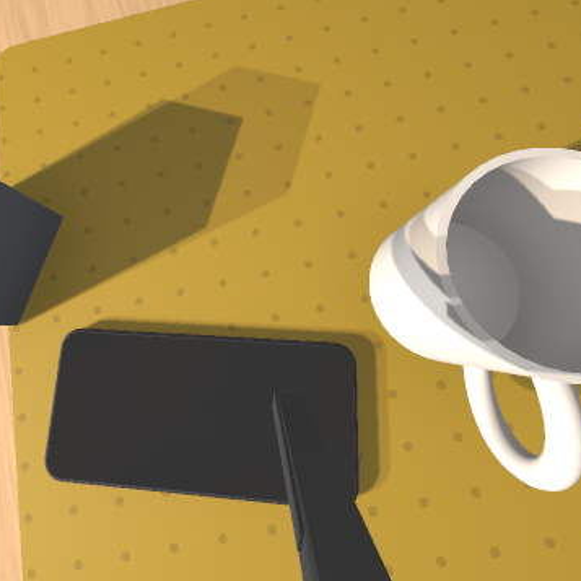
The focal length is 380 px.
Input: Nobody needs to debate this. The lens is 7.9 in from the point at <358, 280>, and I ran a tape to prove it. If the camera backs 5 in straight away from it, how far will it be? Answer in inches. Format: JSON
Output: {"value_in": 12.9}
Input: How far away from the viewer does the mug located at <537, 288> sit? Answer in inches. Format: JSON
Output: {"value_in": 7.5}
